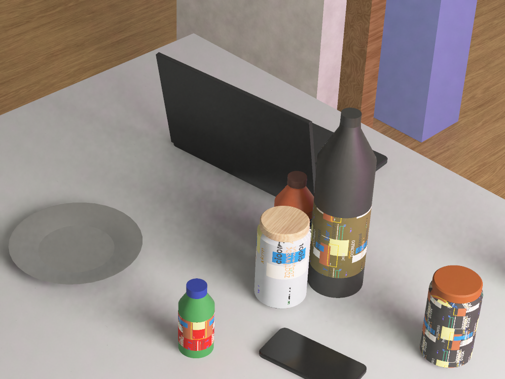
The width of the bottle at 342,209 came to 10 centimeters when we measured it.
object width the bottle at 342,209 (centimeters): 10
